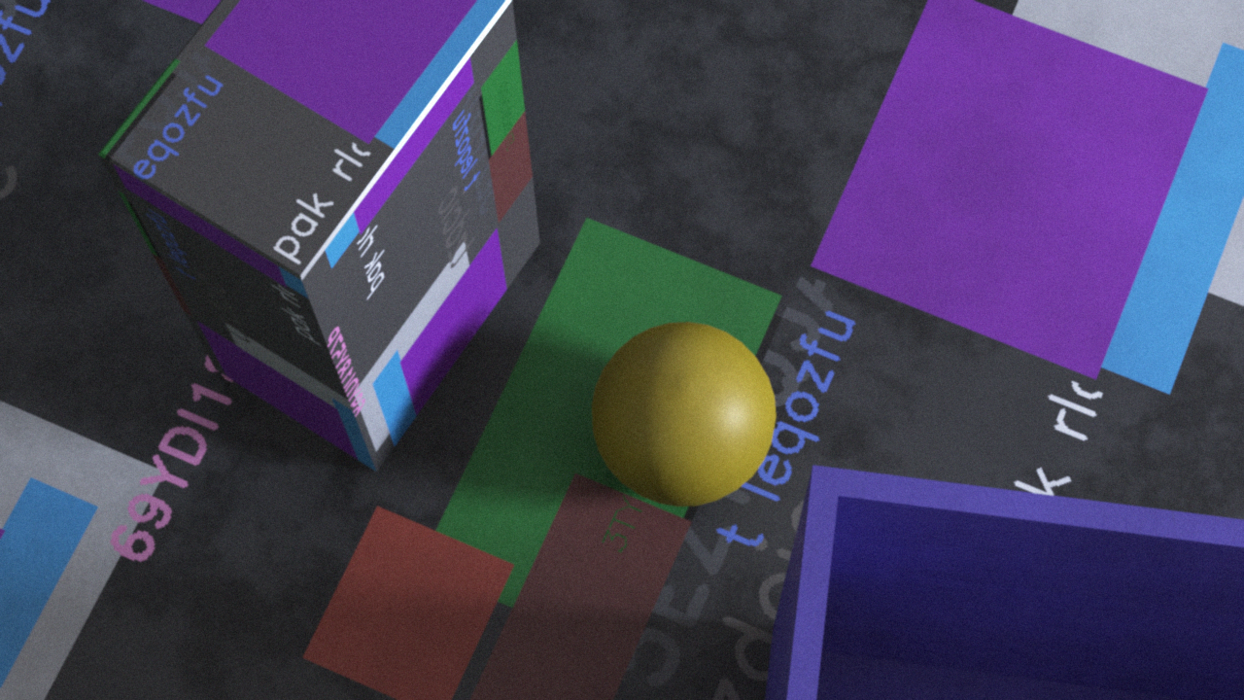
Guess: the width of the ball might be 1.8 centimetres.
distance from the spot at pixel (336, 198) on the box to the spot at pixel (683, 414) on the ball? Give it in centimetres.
It's about 14.3 centimetres.

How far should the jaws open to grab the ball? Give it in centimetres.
About 5.5 centimetres across.

